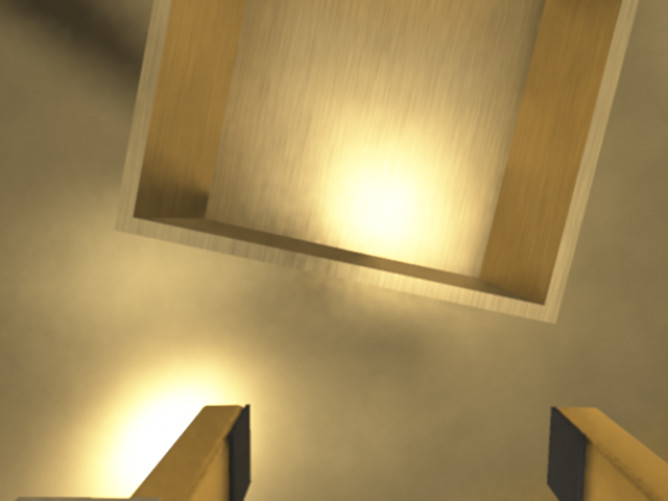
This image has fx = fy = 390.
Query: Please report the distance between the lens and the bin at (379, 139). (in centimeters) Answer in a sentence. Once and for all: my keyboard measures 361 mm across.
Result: It's roughly 23.2 centimeters from the lens.
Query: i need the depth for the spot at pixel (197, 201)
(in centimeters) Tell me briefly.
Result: Roughly 22.2 centimeters from the viewpoint.
